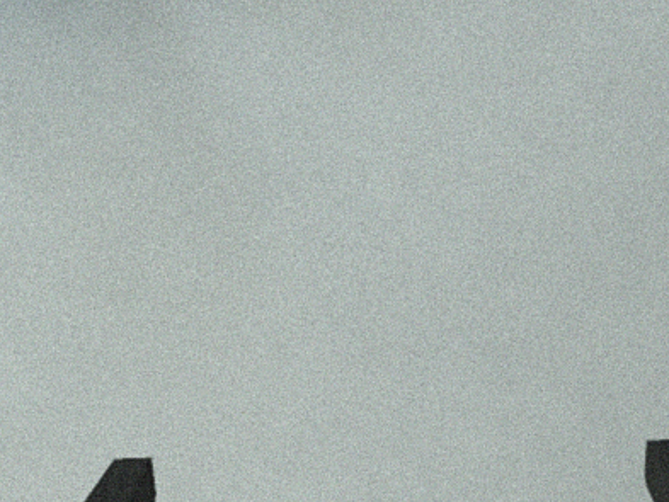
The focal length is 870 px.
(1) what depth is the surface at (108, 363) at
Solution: 304 mm
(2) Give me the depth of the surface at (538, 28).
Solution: 261 mm
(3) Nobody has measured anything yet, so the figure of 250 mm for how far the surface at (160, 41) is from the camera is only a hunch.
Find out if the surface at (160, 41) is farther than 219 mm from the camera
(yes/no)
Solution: yes
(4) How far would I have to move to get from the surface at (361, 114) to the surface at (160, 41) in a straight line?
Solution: 65 mm
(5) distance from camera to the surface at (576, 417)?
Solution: 304 mm
